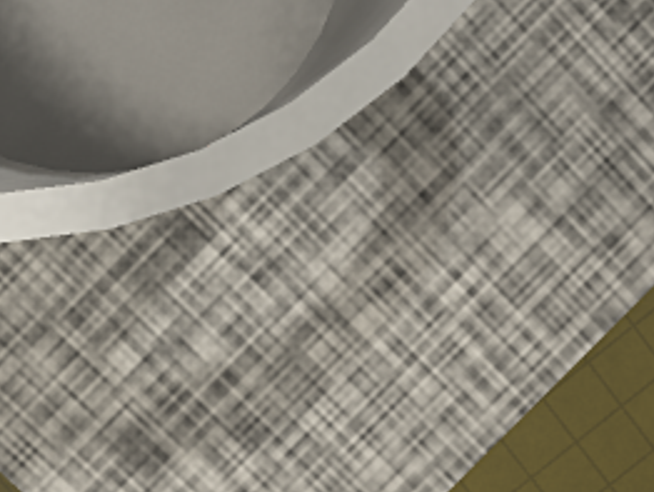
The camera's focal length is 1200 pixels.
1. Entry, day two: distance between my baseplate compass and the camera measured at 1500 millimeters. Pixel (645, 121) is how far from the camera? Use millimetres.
184 millimeters
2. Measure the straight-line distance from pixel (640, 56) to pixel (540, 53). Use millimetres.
15 millimeters
